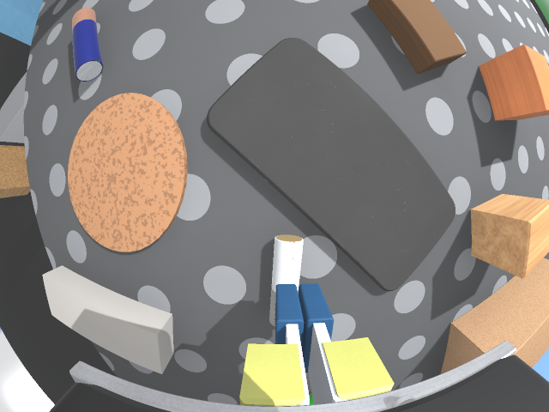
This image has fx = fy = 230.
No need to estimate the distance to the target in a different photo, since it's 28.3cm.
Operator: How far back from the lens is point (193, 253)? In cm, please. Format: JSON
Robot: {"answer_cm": 12}
